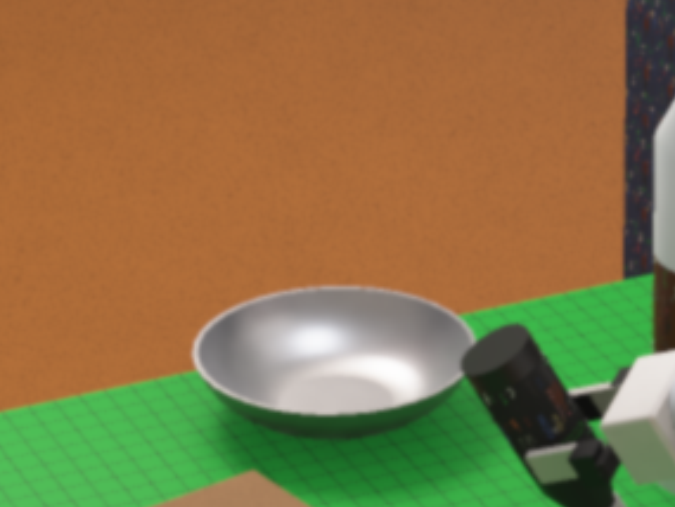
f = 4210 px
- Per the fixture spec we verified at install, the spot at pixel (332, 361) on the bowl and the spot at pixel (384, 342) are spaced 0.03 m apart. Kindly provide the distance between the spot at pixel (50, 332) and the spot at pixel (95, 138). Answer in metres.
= 0.4
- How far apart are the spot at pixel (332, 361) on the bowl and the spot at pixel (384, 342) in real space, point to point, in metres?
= 0.03
